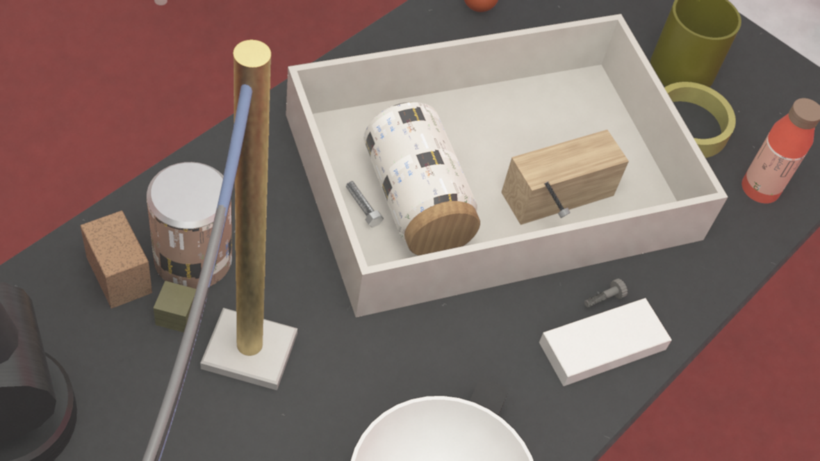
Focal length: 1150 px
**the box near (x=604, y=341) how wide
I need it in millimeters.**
Roughly 54 millimetres.

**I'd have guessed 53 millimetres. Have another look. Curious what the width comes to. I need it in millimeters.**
Roughly 54 millimetres.

